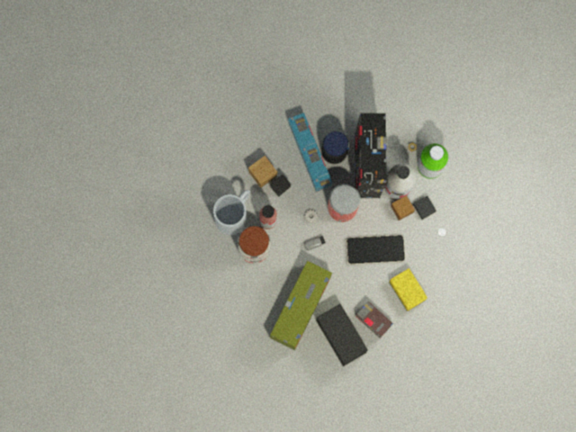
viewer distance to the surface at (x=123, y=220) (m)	4
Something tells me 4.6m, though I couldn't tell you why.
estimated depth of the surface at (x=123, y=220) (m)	4
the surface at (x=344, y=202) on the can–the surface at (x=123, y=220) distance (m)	0.5
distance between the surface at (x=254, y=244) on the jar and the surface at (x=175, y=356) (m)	0.3
